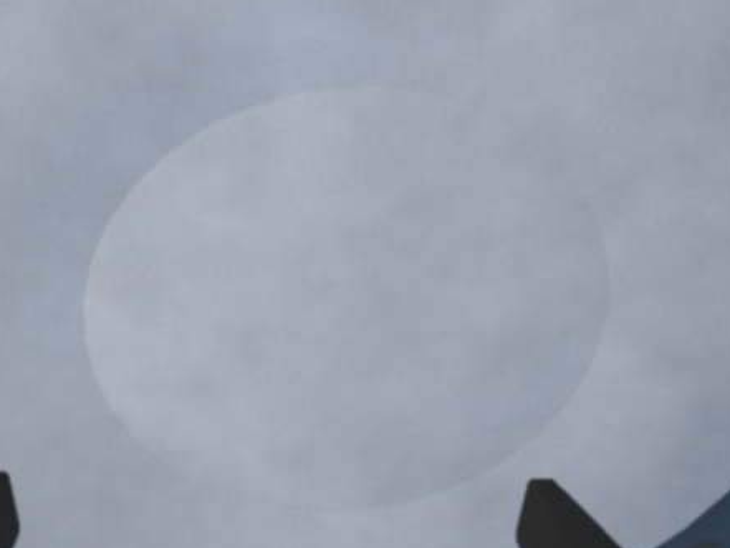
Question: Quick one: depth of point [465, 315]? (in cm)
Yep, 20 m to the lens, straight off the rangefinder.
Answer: I think there's been a mix-up: it looks like 19.9 centimetres, not 20 m.

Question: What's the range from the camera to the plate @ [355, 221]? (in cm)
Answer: ~17.8 centimetres

